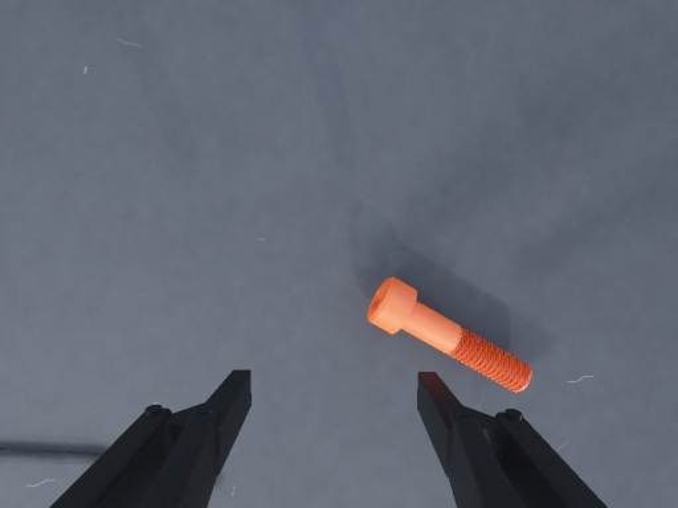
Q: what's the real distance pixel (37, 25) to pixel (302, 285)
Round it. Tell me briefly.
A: Roughly 0.18 m.
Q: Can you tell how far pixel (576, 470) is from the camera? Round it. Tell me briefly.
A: About 0.21 m from the camera.
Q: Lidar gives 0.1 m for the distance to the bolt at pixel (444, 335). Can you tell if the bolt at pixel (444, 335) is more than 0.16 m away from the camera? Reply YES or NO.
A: NO
